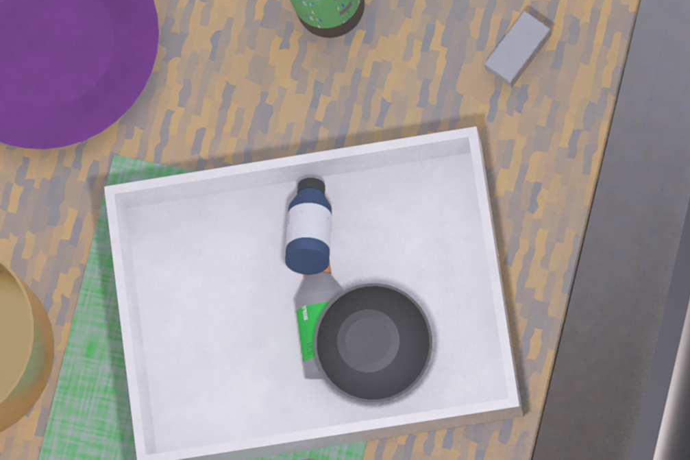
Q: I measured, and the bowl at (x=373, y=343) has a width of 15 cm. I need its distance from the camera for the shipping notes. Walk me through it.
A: True span ≈ 15.0 cm (your figure)
Opposite edges: (314, 342), (432, 342)
Span in pixels = 432 − 314 = 118 px
Focal length ≈ 2920 px
Distance from the camera = focal length × true span ÷ span in pixels = 2920 × 15.0 ÷ 118 = 371.2 cm
